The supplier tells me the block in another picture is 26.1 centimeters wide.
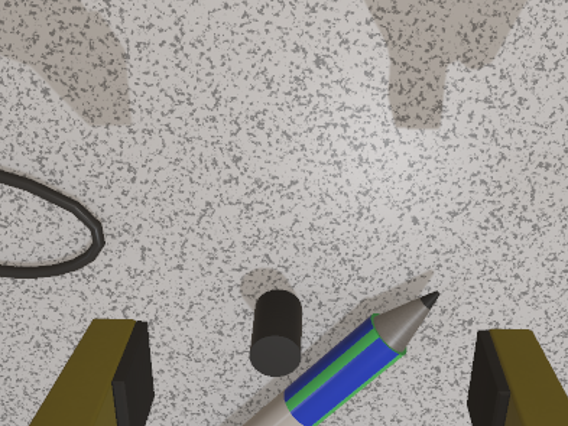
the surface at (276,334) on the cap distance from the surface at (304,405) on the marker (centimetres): 3.8
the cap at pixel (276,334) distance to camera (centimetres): 21.3
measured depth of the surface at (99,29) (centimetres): 19.6
